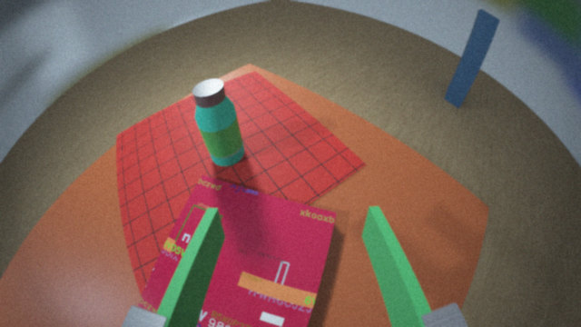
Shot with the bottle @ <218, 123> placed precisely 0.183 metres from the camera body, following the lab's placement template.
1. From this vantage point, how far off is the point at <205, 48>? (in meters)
That's 2.121 metres.
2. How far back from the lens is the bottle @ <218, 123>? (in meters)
It's 0.183 metres, as stated.
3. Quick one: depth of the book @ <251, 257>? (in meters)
Depth: 0.16 metres.
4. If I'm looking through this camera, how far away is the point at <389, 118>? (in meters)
1.311 metres.
